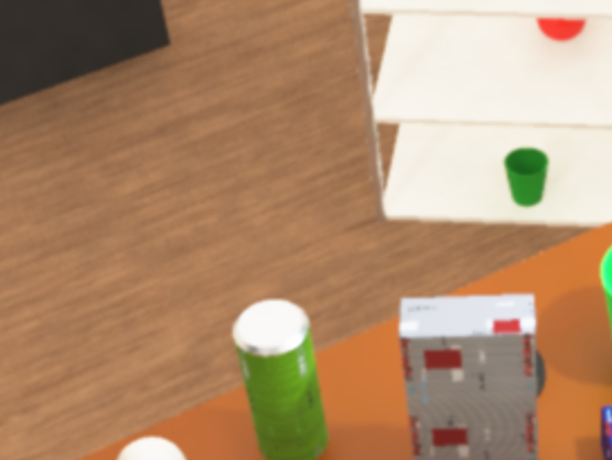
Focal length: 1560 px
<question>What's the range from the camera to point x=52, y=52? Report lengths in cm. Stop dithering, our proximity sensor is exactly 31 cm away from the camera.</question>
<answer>Its depth is about 294.7 cm.</answer>
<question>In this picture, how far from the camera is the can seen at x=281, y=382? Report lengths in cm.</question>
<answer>111.3 cm or so.</answer>
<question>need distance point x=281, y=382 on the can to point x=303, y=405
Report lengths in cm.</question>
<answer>Around 3.4 cm.</answer>
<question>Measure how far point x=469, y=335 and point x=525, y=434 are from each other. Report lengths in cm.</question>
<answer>Just about 11.1 cm.</answer>
